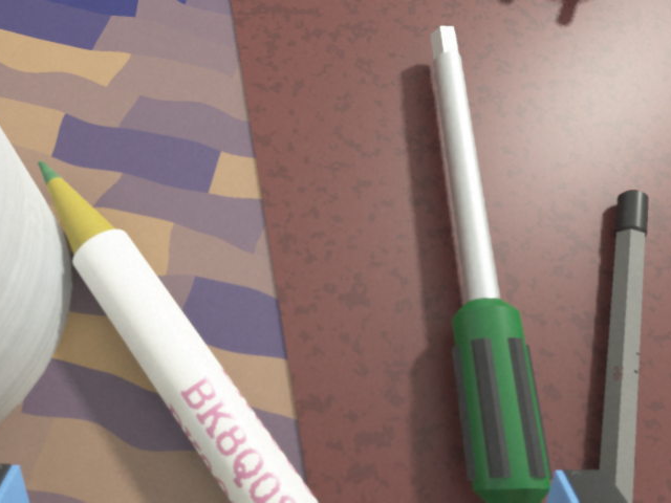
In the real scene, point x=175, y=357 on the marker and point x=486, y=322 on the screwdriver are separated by 65 mm, point to point.
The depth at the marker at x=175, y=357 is 113 mm.
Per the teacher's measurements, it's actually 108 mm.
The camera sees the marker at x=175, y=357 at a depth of 108 mm.
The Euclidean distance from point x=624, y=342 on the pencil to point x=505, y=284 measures 27 mm.
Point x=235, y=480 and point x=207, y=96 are 96 mm apart.
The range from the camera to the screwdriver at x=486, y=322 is 119 mm.
